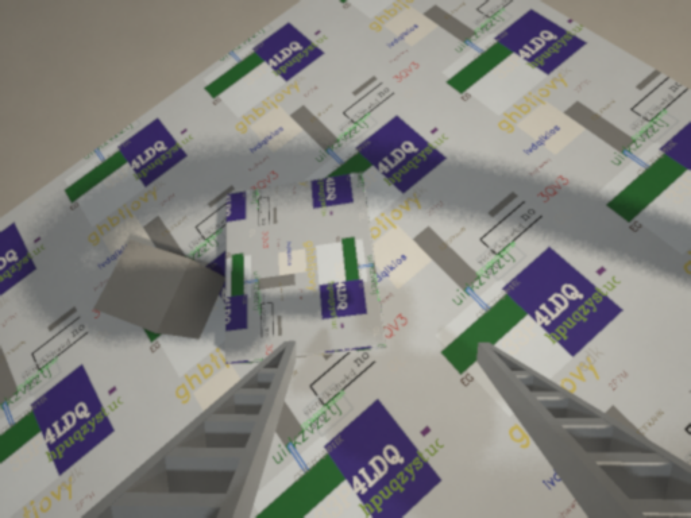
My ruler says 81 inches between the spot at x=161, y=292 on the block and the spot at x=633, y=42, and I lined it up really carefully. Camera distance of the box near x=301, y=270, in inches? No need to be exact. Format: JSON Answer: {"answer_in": 12}
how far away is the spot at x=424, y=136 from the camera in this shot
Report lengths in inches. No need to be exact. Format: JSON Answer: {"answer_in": 15}
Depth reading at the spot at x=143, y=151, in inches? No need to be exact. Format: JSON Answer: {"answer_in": 17}
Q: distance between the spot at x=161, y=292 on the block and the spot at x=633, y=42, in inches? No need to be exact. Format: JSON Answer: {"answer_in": 81}
